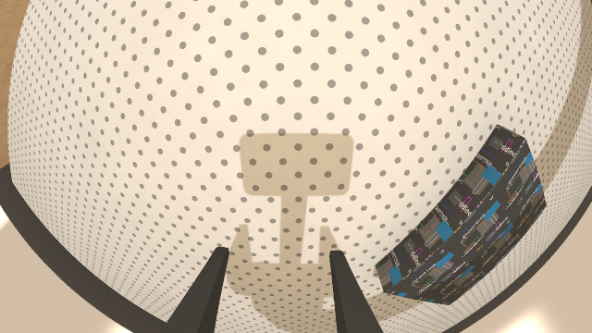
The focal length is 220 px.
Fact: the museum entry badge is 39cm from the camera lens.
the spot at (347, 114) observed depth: 11.5cm.
